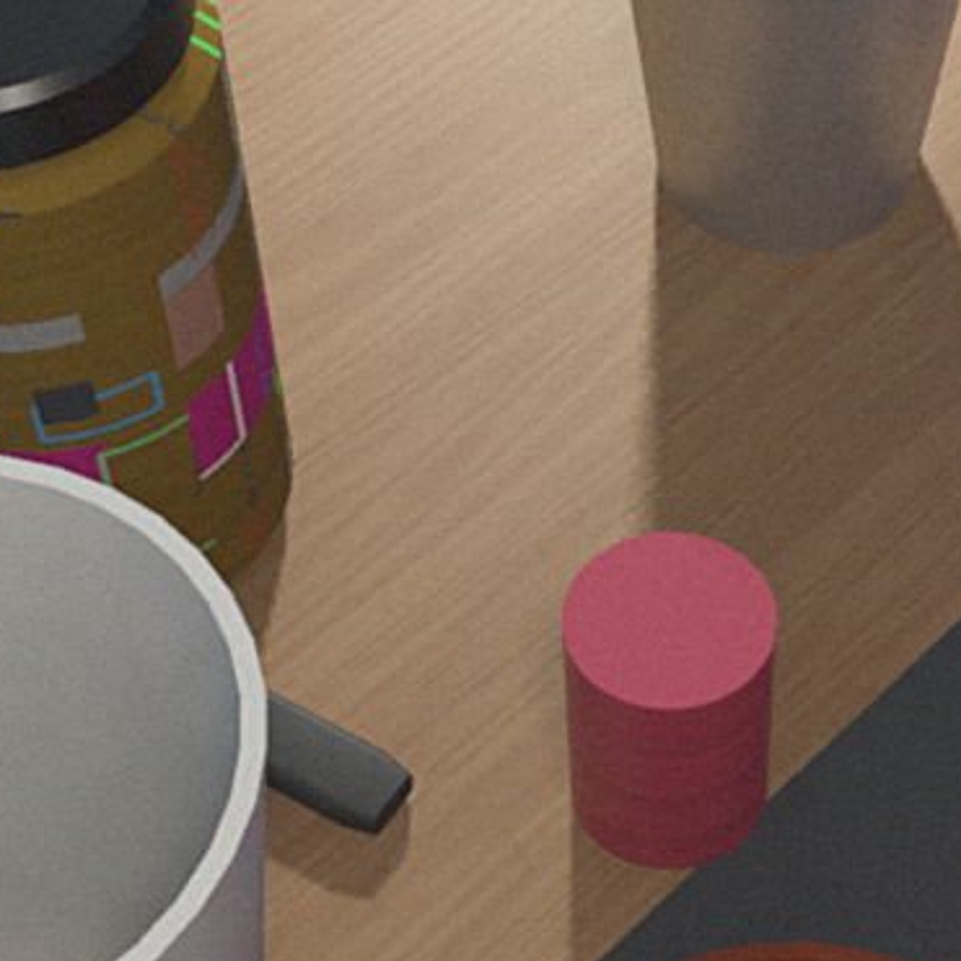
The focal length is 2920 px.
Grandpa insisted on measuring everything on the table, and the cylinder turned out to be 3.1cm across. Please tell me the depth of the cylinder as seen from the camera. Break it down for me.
True size = 3.1 cm (your figure)
Endpoints: (565, 700), (770, 700)
Size in pixels = 770 − 565 = 205 px
Distance from the camera = focal length × true size / size in pixels = 2920 × 3.1 / 205 = 44.2 cm
